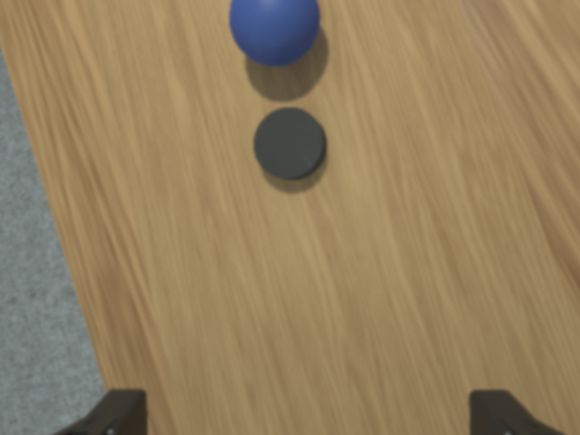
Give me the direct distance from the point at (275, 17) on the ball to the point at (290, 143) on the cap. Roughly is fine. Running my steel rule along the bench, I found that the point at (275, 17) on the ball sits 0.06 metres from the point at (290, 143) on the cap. 0.06 metres
